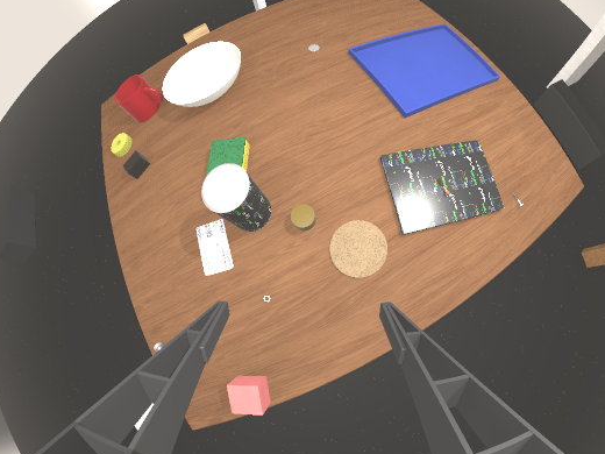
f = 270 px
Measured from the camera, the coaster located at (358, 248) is 39.8 centimeters away.
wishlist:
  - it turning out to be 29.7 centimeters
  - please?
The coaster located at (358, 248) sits 39.8 centimeters from the camera.
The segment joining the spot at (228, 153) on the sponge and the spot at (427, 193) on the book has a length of 33.6 centimeters.
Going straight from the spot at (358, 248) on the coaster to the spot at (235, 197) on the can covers 19.8 centimeters.
